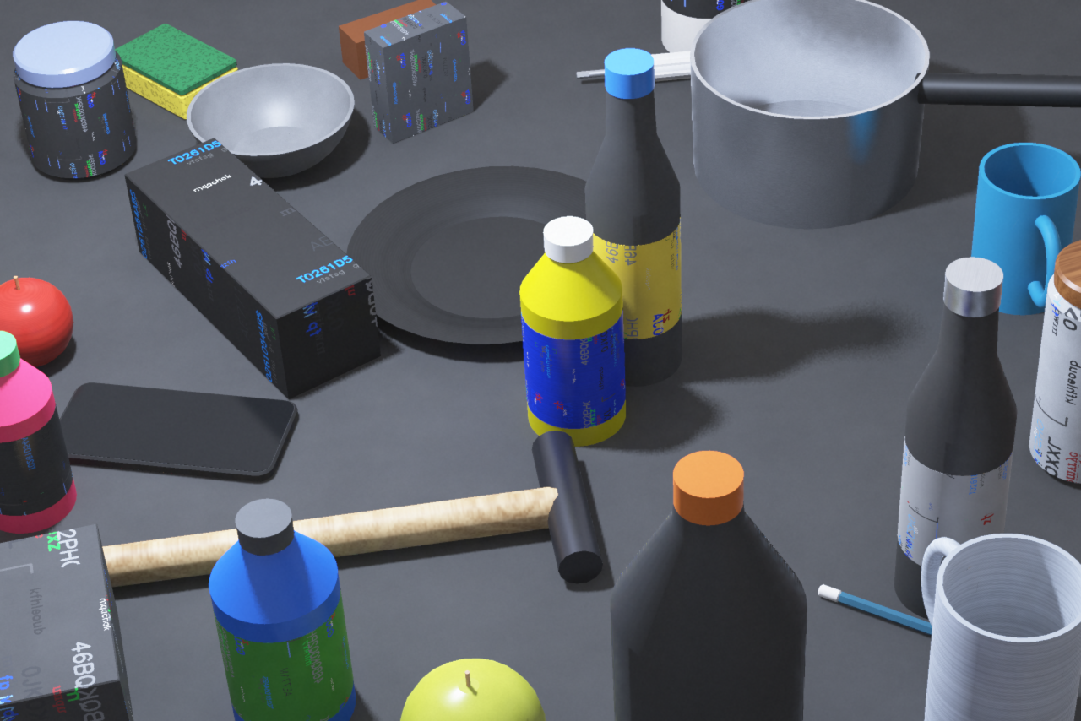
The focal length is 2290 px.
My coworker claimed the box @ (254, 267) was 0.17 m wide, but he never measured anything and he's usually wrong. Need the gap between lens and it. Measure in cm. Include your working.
Real size: about 9.9 cm
Edge pixels: (203, 314), (301, 215)
Size in the image = sqrt((301 - 203)^2 + (314 - 215)^2) = 139 px
Depth = focal length * real size / size in the image = 2290 * 9.9 / 139 = 163.1 cm
